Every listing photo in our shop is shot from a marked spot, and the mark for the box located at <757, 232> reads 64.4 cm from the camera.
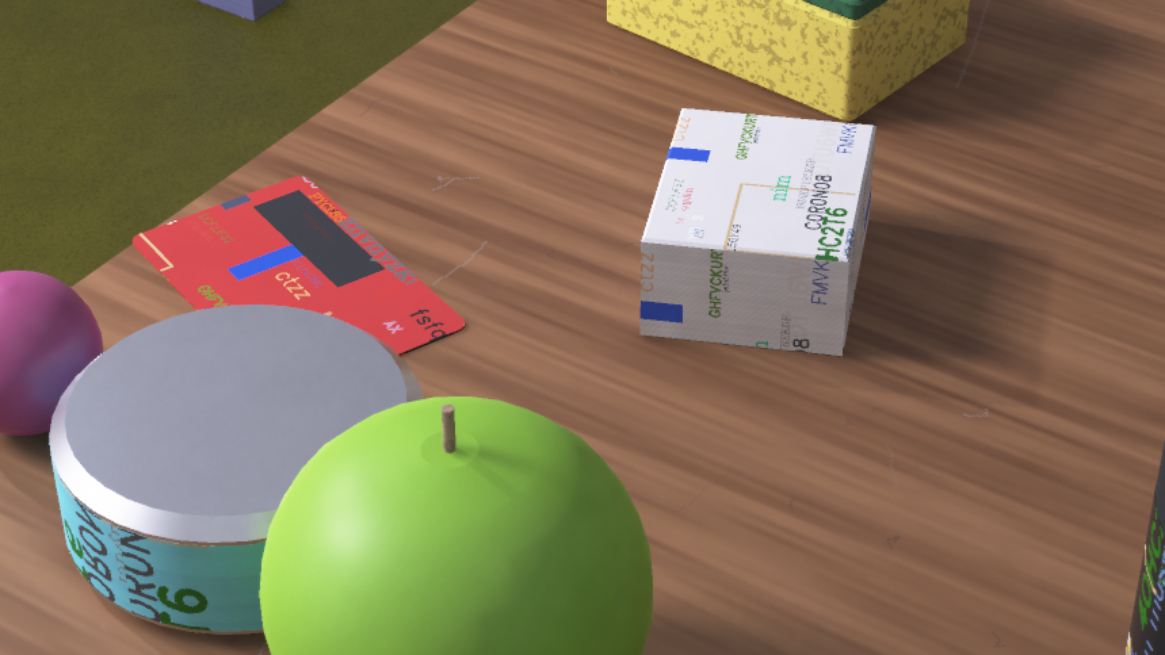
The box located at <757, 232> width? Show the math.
Distance = 64.4 cm, as given
Opposite edges: (649, 218), (863, 241)
Size in the image = √((863 - 649)² + (241 - 218)²) = 215 px
Focal length ≈ 2600 px
True size = distance × size in the image / focal length = 64.4 × 215 / 2600 = 5.3 cm
